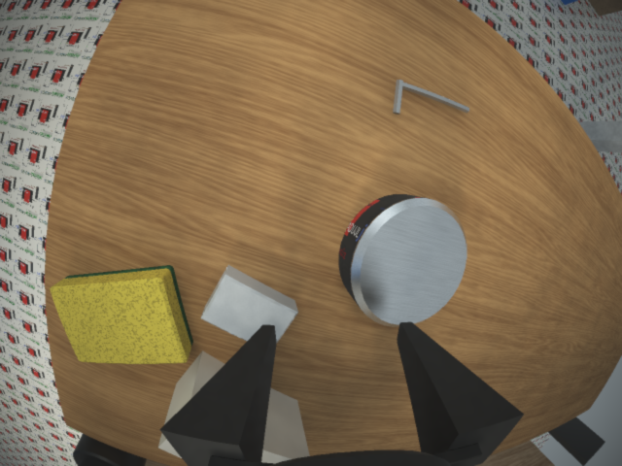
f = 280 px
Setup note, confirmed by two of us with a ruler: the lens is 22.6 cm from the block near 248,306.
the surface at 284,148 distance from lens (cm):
23.1
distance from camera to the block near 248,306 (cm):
22.6
